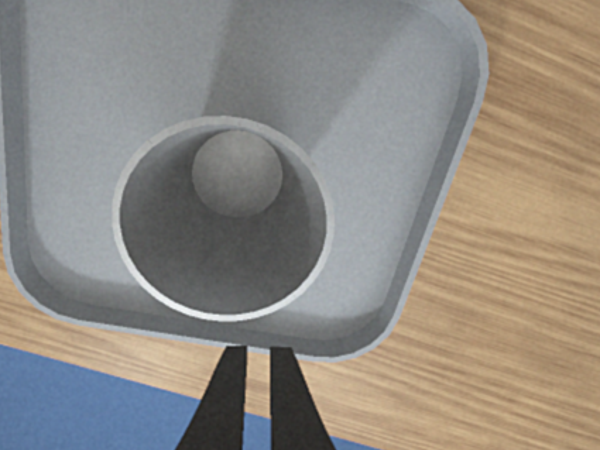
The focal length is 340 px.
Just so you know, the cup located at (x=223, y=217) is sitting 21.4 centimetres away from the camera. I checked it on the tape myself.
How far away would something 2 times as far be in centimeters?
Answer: 42.8
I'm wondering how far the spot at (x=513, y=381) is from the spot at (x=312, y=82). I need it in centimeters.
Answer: 28.5
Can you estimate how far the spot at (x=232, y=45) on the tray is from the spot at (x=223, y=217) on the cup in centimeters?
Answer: 10.2
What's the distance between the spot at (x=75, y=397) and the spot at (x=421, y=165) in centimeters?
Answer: 171
